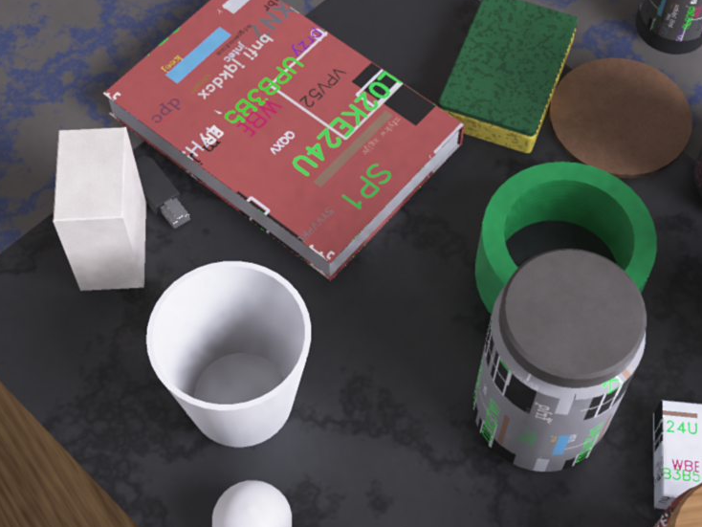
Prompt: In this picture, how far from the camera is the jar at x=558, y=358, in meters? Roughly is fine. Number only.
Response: 0.62

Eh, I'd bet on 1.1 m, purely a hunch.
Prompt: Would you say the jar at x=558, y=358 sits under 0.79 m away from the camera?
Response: Yes

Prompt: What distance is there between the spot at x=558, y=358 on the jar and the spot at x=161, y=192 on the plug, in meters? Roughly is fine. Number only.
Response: 0.3

